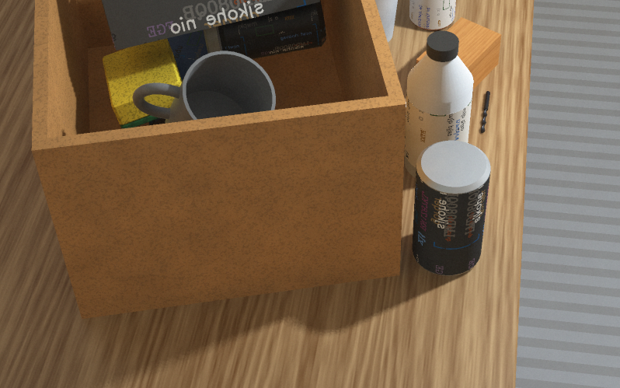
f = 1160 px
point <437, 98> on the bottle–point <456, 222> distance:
13cm
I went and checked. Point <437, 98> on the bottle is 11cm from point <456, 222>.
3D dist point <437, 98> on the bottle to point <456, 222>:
11cm
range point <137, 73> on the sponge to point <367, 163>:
24cm
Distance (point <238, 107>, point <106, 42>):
26cm
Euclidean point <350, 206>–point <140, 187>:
16cm
